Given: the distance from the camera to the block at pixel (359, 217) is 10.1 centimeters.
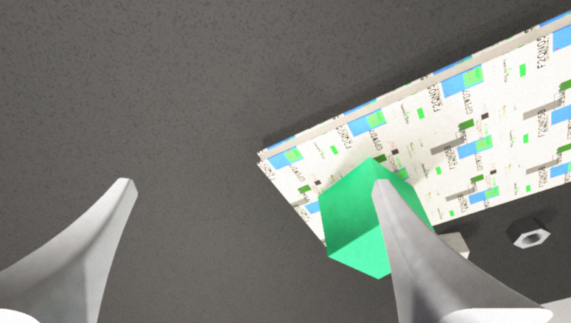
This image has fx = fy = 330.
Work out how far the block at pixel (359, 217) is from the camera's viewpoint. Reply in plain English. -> The distance between the lens and the block at pixel (359, 217) is 10.1 centimeters.
